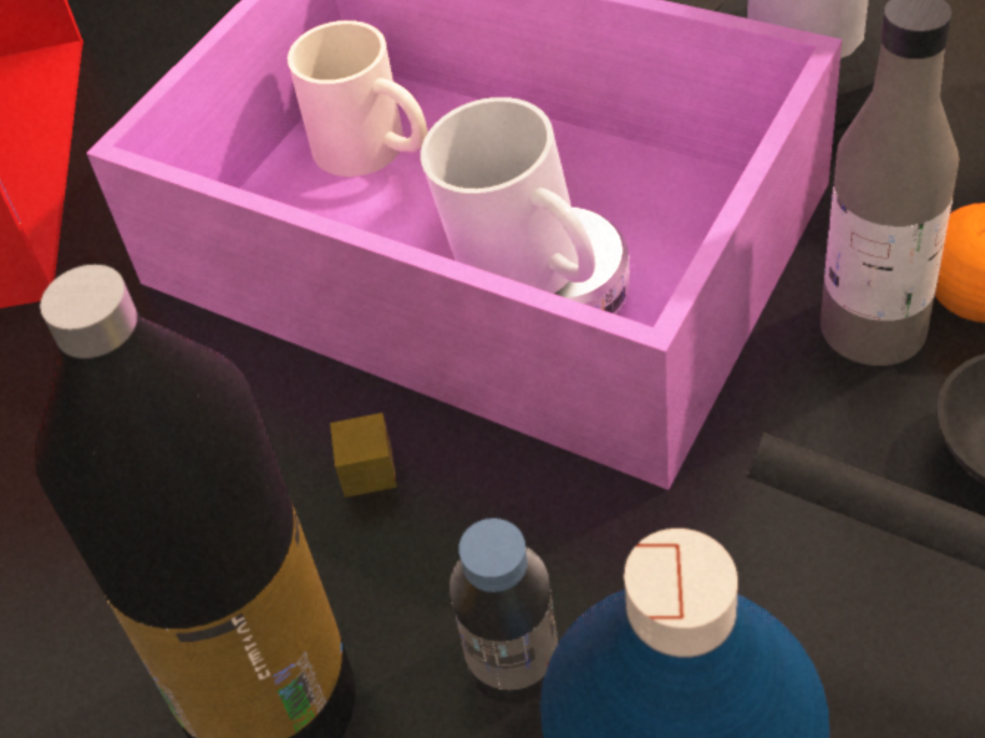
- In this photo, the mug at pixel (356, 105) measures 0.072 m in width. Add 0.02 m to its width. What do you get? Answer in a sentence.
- That would be 0.092 m.
